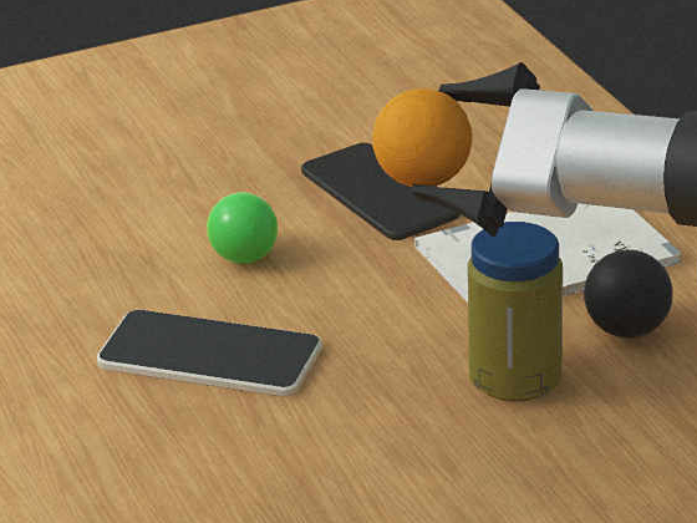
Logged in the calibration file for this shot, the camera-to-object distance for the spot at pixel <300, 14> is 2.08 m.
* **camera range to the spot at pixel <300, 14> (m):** 2.08
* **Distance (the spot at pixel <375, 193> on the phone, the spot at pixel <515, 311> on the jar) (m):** 0.27
